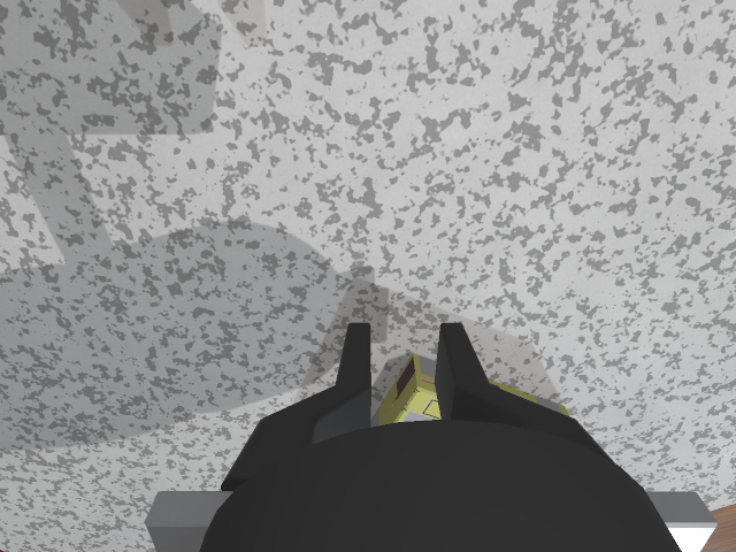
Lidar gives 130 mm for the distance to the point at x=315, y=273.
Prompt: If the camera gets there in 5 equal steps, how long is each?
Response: 26 mm.

